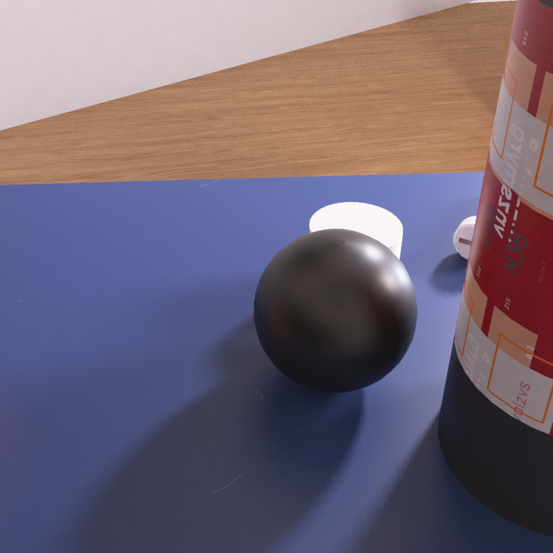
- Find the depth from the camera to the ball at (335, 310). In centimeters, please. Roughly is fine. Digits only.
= 26
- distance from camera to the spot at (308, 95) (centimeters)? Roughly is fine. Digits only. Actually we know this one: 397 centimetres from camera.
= 397
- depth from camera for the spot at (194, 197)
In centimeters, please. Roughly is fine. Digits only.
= 40
